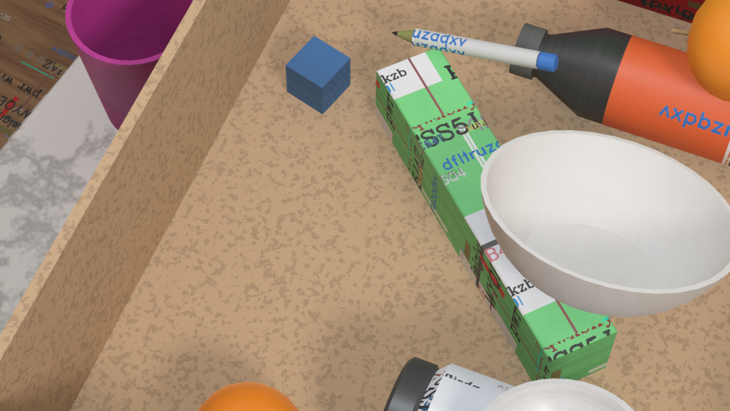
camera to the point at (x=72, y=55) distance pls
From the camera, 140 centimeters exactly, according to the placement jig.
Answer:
140 centimeters.
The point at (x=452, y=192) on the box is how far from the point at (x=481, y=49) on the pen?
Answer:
Around 6.2 centimeters.
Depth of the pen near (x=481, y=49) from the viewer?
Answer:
Around 62.8 centimeters.
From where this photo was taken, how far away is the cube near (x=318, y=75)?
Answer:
Around 64.9 centimeters.
